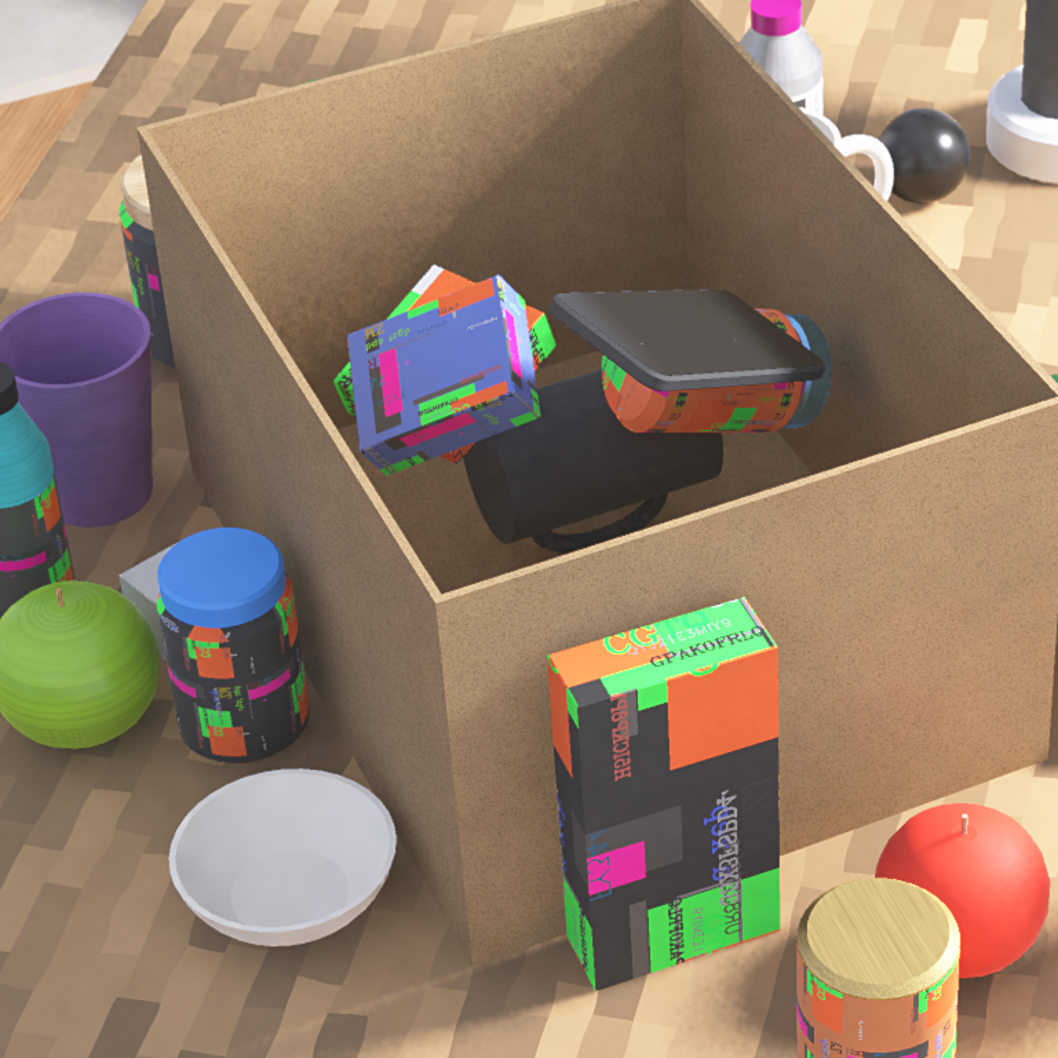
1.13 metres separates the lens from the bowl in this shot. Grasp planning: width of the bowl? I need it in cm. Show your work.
Depth = 113.0 cm (your figure)
Edges: (170, 857), (393, 857)
Size in pixels = 393 - 170 = 223 px
Focal length: about 3190 px
Actual size = depth * size in pixels / focal length = 113.0 * 223 / 3190 = 7.9 cm
